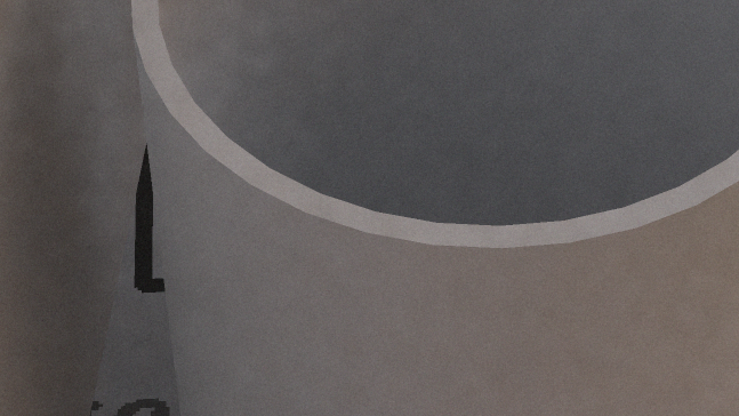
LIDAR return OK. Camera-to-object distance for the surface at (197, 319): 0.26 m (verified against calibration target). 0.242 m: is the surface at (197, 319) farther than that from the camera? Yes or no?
Yes.

